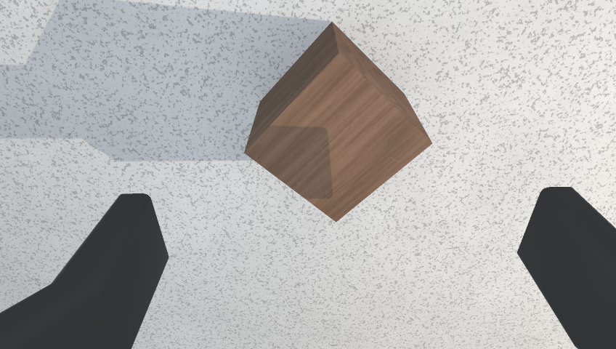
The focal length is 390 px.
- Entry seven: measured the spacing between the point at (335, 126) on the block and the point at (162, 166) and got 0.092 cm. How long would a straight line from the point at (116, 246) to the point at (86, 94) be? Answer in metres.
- About 0.099 meters apart.
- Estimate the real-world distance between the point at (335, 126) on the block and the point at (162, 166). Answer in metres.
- That 0.092 cm doesn't fit this picture. I'd estimate 0.092 meters.
